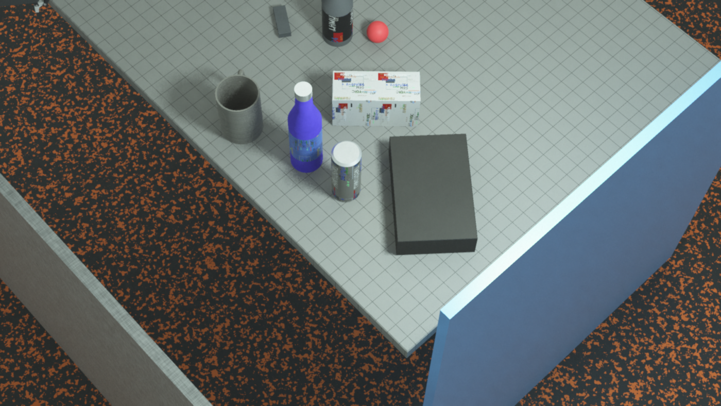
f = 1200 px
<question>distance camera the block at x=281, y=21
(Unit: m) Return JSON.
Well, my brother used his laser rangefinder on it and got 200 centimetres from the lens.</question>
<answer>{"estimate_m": 2}</answer>
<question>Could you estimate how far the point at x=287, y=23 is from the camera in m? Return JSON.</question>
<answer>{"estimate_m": 2}</answer>
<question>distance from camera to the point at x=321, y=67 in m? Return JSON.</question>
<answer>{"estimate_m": 1.97}</answer>
